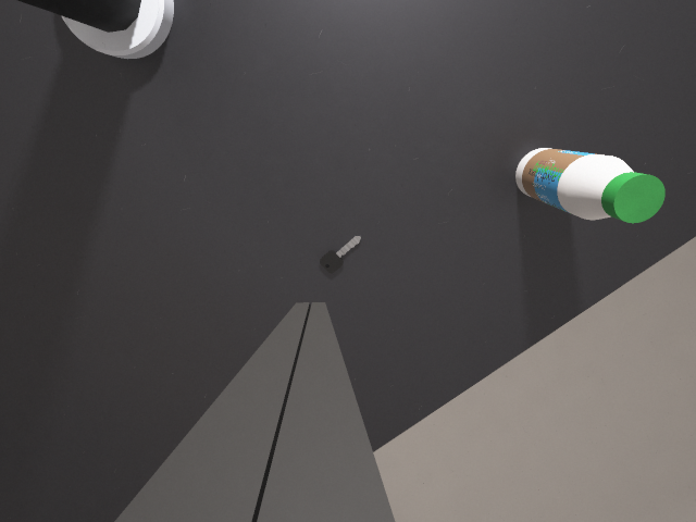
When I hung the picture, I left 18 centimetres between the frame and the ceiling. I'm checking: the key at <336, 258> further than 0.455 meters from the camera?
Nope.
